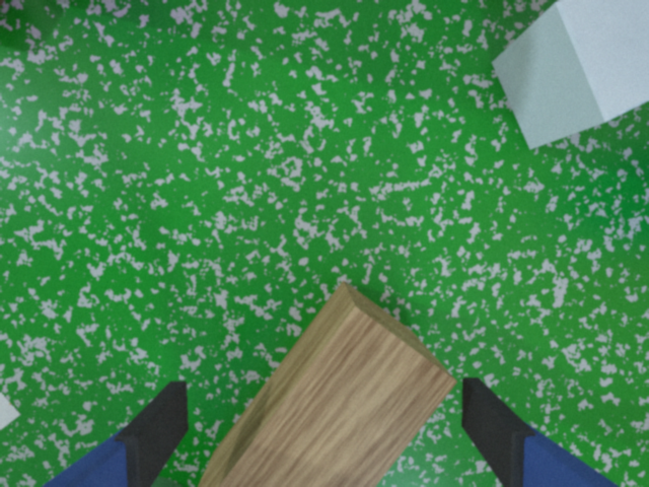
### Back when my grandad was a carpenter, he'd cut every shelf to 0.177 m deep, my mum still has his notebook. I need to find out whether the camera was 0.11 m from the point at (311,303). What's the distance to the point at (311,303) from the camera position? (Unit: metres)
I'd estimate 0.145 m.

